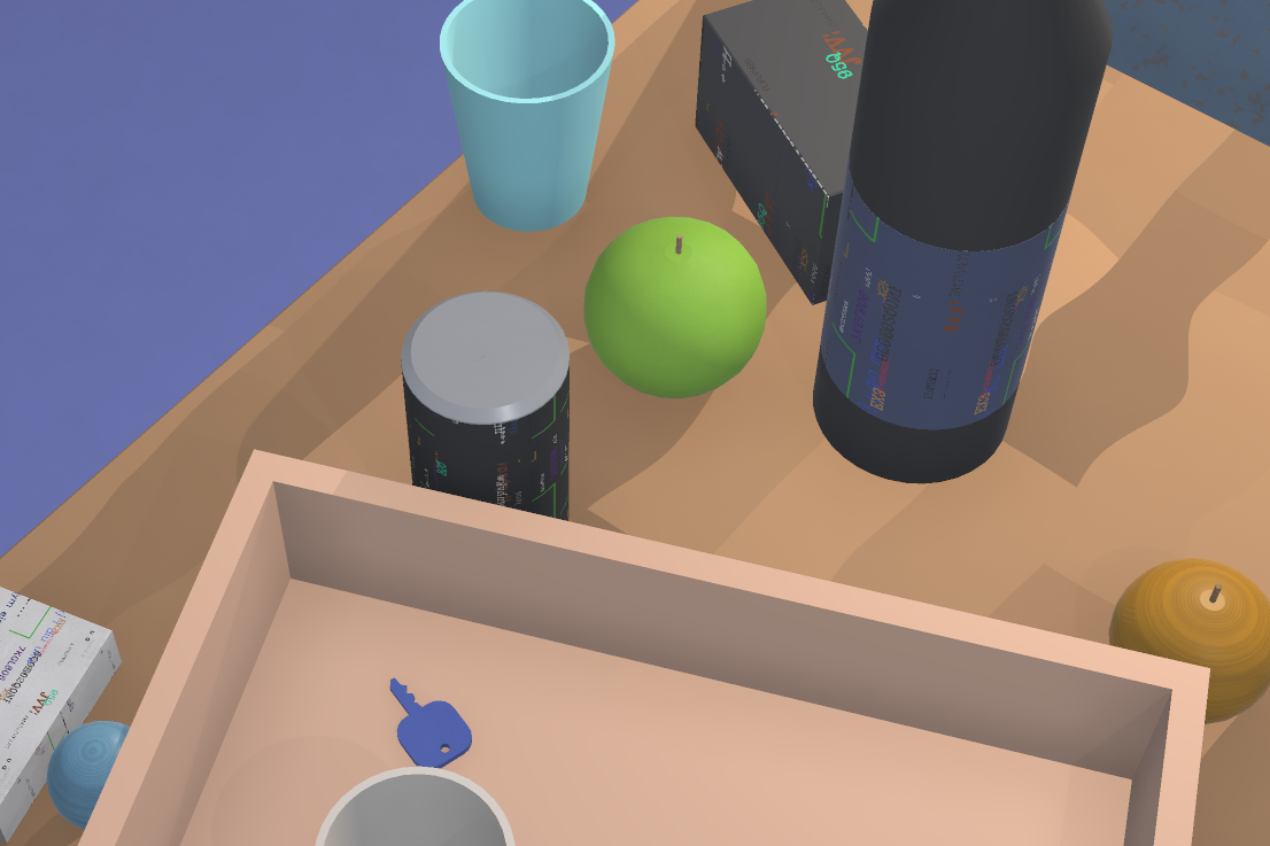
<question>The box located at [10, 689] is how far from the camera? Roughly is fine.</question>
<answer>Depth: 87 cm.</answer>
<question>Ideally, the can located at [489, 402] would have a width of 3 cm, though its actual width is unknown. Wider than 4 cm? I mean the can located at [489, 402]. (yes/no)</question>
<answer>yes</answer>
